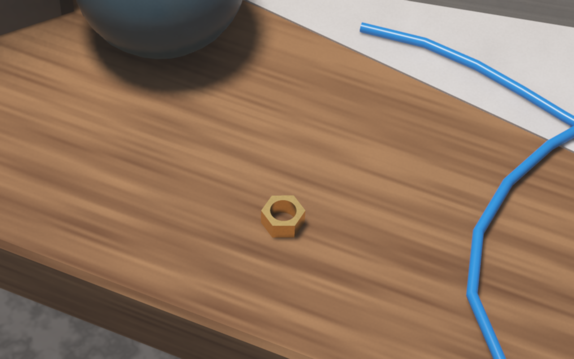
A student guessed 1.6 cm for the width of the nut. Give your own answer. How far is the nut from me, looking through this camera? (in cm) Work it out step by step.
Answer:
Physical span ≈ 1.5 cm
Endpoints: (261, 216), (304, 216)
Span in pixels = 304 - 261 = 43 px
Focal length ≈ 1480 px
Depth = focal length · physical span / span in pixels = 1480 · 1.5 / 43 = 51.6 cm
